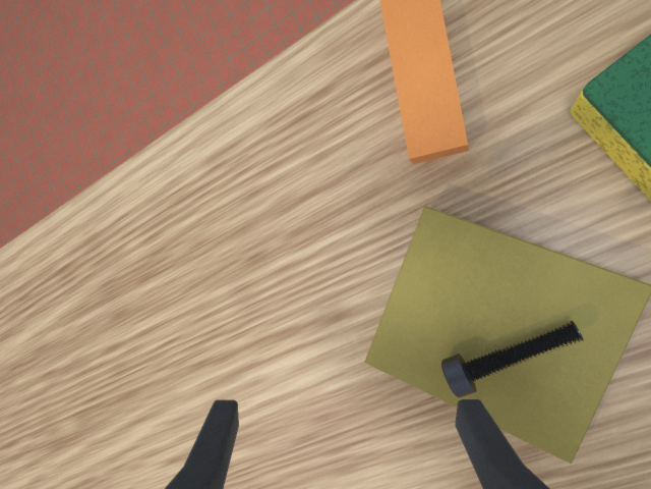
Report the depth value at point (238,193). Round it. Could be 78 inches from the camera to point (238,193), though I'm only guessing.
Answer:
About 11 inches.
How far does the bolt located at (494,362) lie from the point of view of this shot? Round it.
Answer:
About 8 inches.
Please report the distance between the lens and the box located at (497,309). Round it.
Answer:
About 8 inches.
